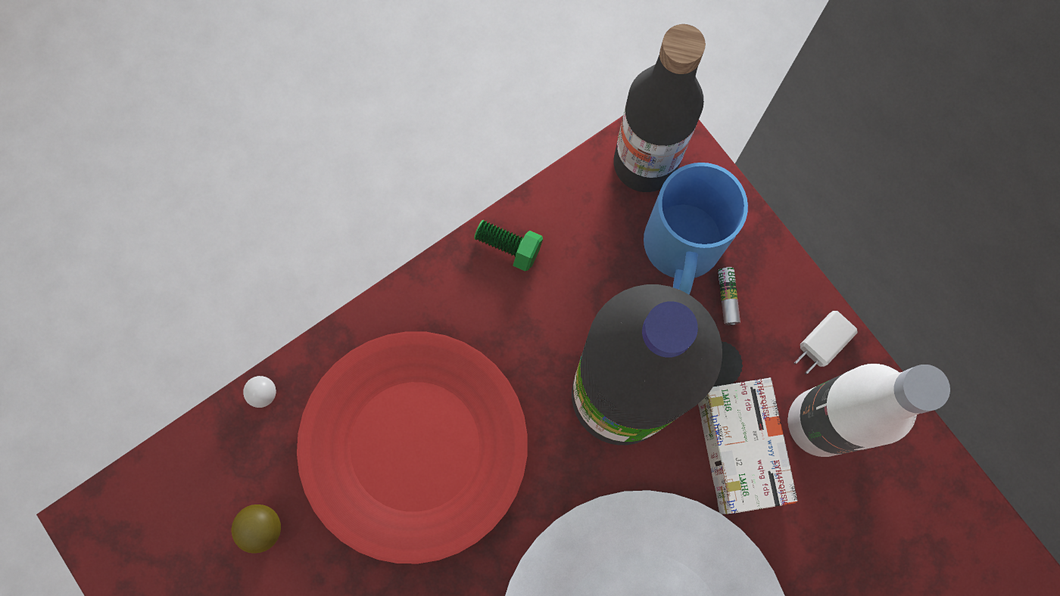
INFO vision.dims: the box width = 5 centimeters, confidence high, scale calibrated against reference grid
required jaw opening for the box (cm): 5
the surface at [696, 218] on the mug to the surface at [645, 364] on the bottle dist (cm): 27
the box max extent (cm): 8
